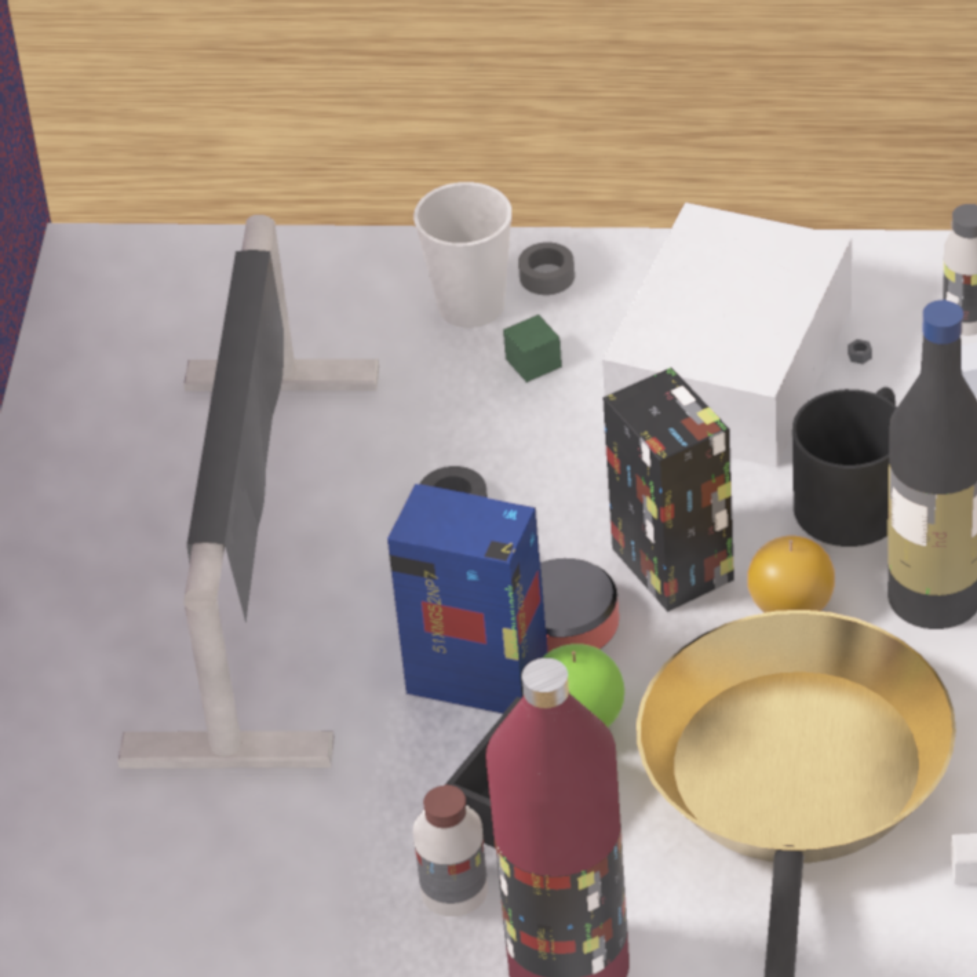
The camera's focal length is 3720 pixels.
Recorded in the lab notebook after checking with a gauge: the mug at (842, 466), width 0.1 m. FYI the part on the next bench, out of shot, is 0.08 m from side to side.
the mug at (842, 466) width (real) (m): 0.1
